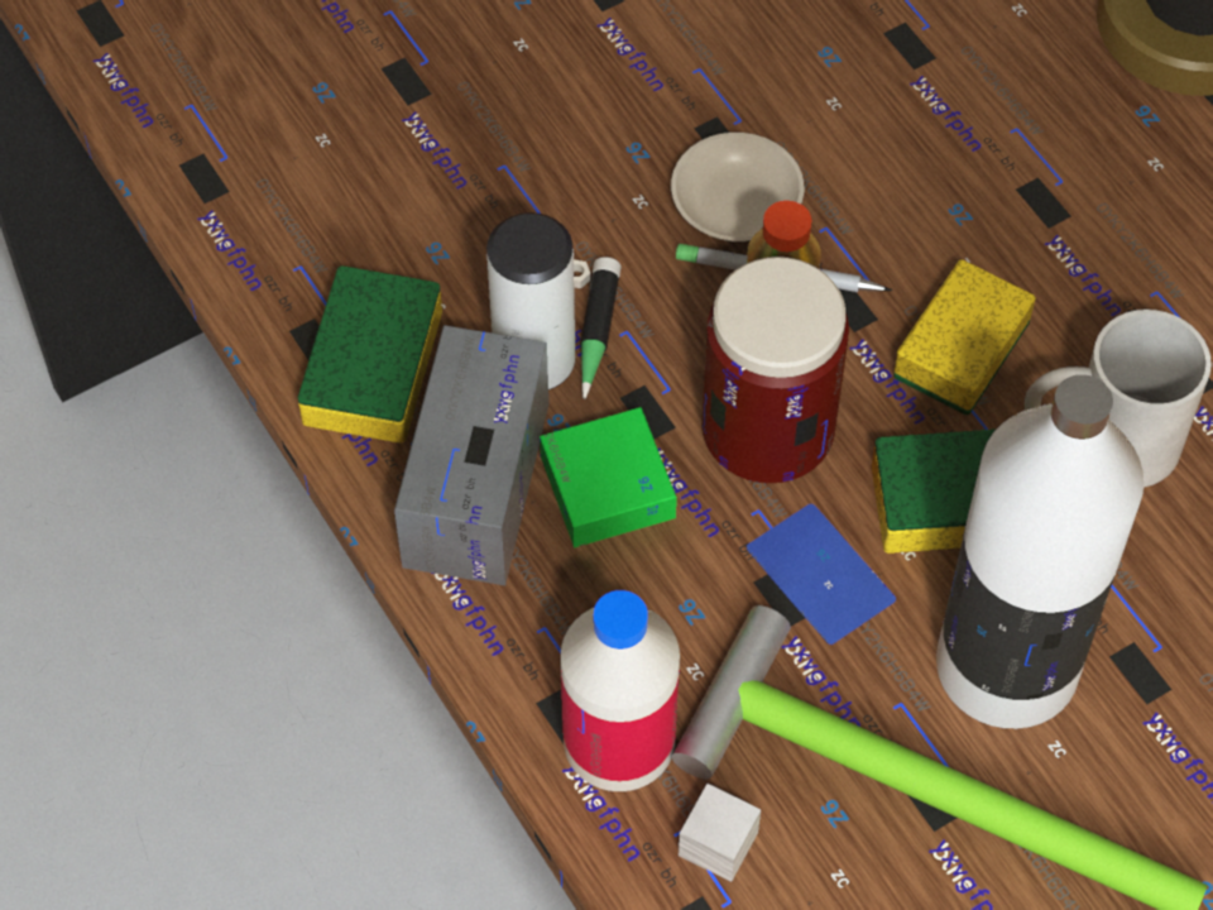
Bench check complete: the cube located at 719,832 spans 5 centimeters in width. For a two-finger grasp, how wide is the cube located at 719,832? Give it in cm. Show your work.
Actual size ≈ 5.0 cm, as given
So the width is 5.0 cm.
